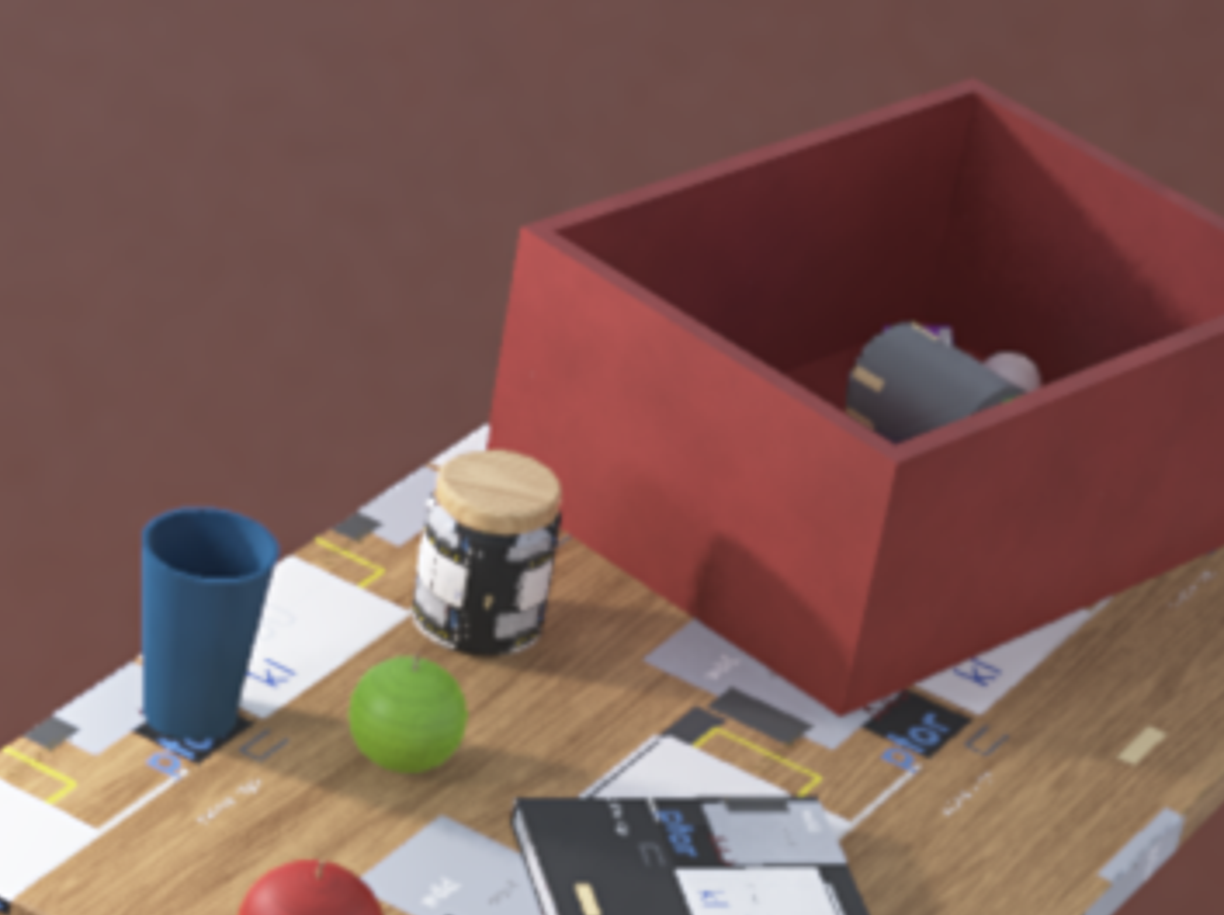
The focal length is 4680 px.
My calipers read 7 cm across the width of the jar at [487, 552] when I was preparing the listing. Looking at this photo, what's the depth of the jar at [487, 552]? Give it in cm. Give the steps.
True size ≈ 7.0 cm (as stated)
Edges: (425, 543), (552, 564)
Apparent size = √((552 − 425)² + (564 − 543)²) = 129 px
Distance = focal length × true size ÷ apparent size = 4680 × 7.0 ÷ 129 = 254.0 cm
